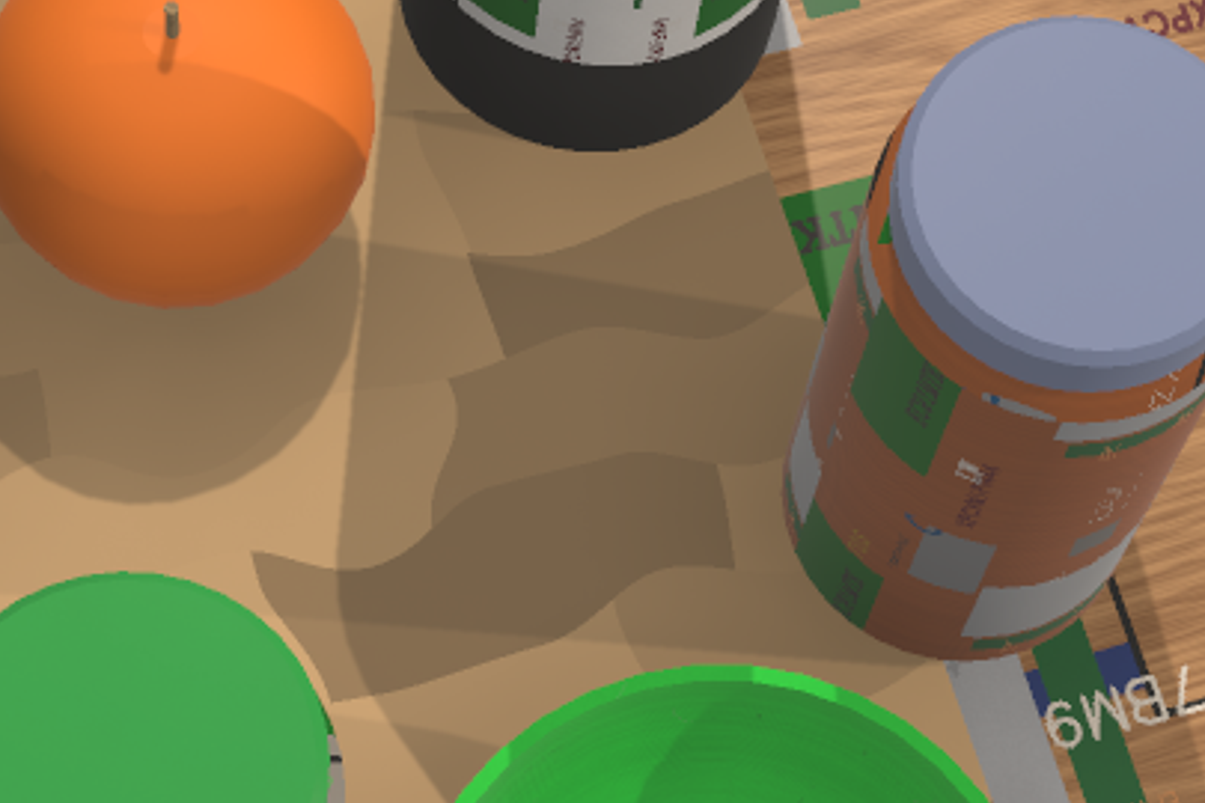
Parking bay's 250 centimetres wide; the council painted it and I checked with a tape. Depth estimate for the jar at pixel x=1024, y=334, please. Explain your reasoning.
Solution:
Actual size: about 6.4 cm
Edges: (849, 252), (1195, 425)
Apparent size = sqrt((1195 - 849)^2 + (425 - 252)^2) = 387 px
Focal length: about 4330 px
Depth = focal length * actual size / apparent size = 4330 * 6.4 / 387 = 71.6 cm
